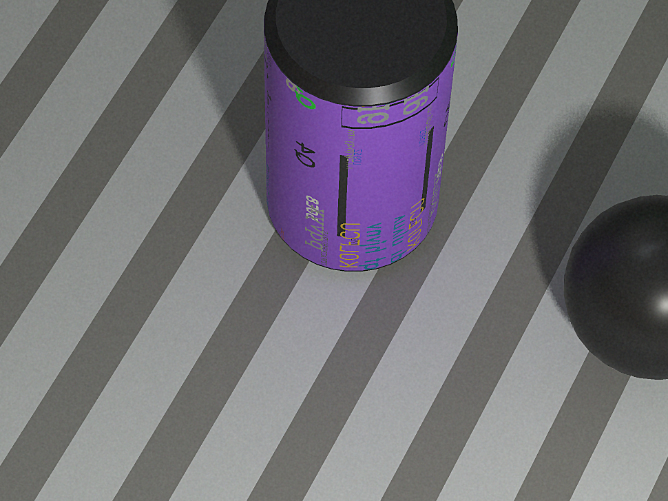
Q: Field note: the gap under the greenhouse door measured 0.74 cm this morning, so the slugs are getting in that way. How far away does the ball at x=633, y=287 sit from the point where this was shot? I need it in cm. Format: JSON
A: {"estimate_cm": 77}
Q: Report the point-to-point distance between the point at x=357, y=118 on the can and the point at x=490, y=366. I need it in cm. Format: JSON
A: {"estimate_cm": 12.7}
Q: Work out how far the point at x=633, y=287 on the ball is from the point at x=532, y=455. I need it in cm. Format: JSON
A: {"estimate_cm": 7.7}
